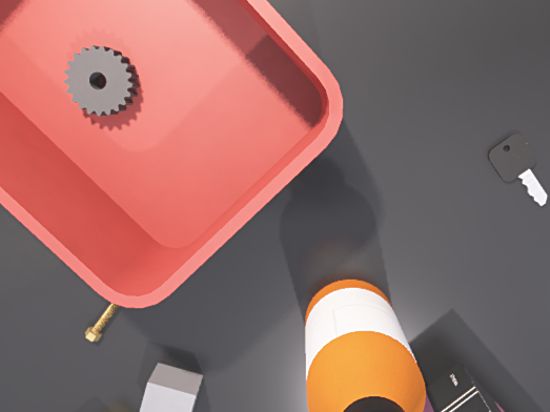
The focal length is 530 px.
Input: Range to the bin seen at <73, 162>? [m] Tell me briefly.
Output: About 0.309 m.
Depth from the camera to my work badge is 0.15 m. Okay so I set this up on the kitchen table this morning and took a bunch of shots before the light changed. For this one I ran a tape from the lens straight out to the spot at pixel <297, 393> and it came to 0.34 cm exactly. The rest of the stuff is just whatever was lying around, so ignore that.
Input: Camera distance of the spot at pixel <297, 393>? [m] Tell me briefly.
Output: It looks closer to 0.336 m, so I'd double-check that 0.34 cm.
